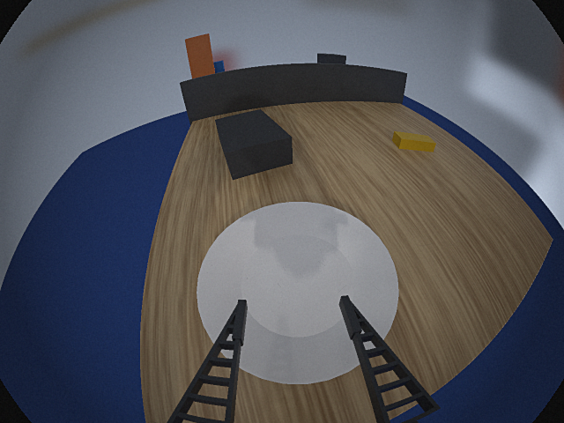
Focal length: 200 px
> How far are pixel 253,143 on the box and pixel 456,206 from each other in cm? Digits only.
38.5
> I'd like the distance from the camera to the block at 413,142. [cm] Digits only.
39.9
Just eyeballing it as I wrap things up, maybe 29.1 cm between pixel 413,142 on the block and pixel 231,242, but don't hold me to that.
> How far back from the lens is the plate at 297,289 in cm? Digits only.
20.6
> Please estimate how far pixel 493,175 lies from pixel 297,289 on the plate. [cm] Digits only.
62.1
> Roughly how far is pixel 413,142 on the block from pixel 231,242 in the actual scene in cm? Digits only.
45.7
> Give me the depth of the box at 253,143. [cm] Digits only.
32.8
